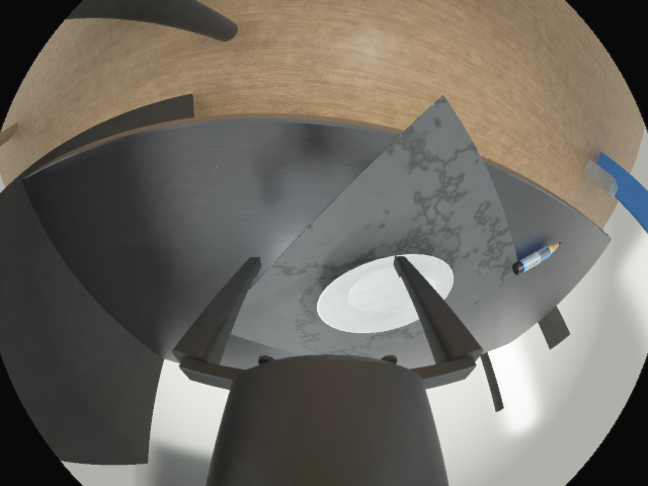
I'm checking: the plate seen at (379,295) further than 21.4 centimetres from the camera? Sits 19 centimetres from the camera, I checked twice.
no

